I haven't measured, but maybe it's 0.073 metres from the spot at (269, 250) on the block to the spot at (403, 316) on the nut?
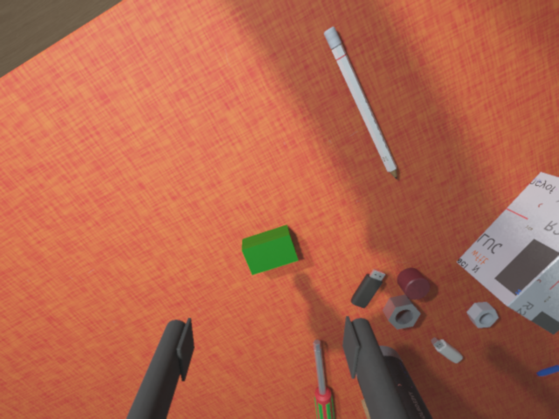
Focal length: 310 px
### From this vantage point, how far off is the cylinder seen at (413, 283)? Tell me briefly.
Close to 0.322 metres.

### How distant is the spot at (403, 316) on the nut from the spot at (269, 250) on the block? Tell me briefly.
0.188 metres

